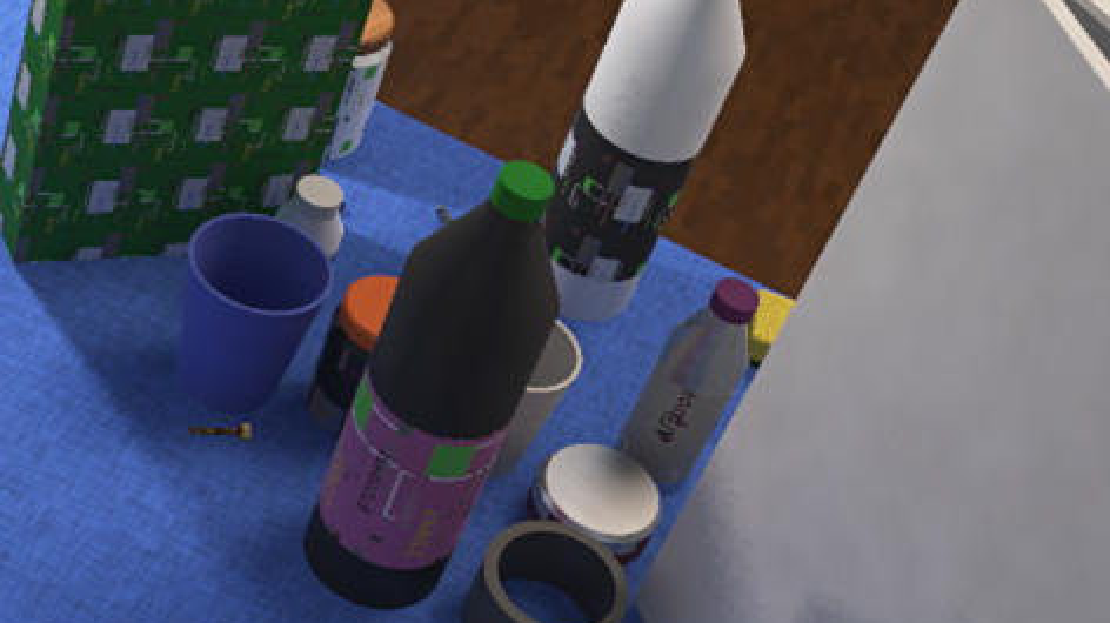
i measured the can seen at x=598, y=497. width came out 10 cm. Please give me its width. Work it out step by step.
Physical span: about 10.0 cm (from the question)
So the width is 10.0 cm.
